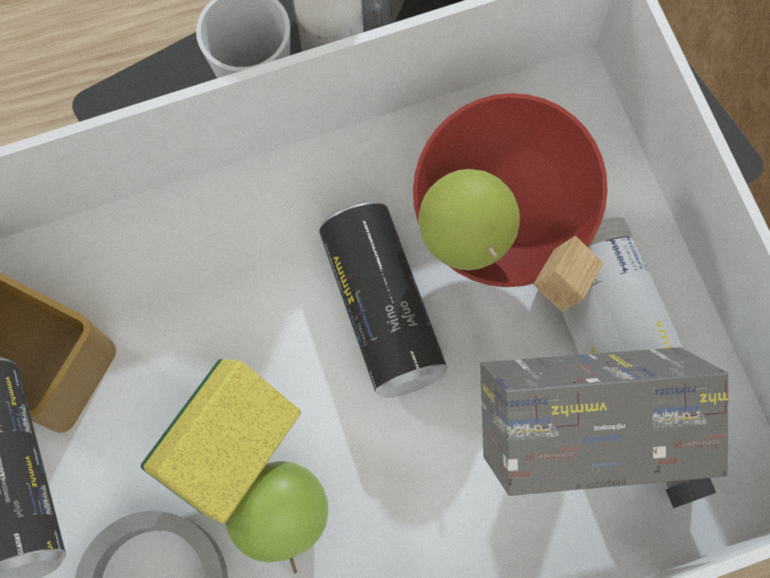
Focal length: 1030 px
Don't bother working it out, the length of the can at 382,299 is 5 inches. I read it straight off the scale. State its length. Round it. 5 inches
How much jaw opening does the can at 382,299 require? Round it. 2 inches
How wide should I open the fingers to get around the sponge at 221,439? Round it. 3 inches
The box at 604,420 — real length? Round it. 5 inches
